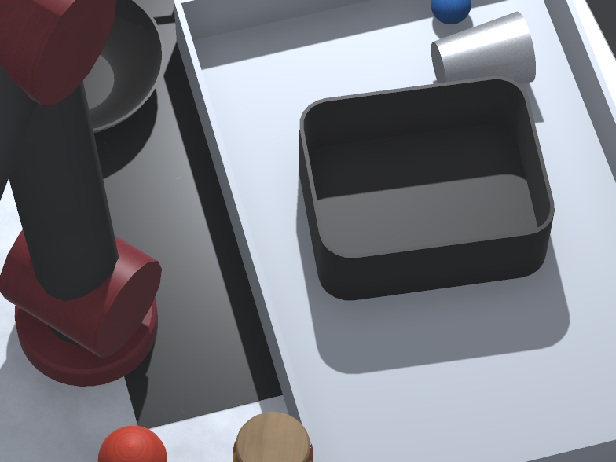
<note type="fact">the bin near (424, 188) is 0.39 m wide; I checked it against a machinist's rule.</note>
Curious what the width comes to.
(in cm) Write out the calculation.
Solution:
Real span ≈ 39.0 cm (given)
Answer: 39.0 cm
